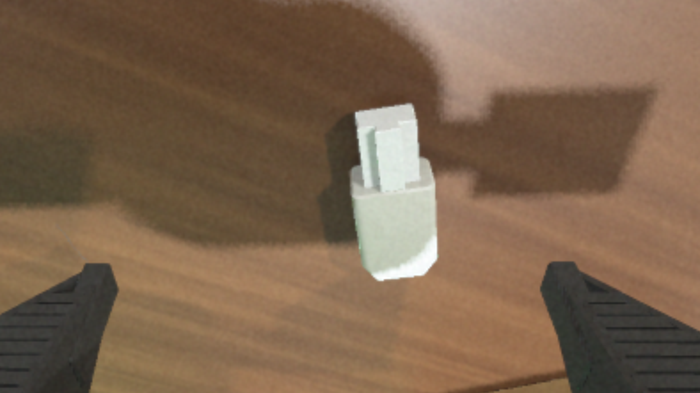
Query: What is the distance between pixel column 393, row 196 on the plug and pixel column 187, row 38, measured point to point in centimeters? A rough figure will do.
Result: 5
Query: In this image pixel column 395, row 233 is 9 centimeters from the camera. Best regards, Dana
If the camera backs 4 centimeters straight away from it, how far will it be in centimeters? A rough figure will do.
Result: 13
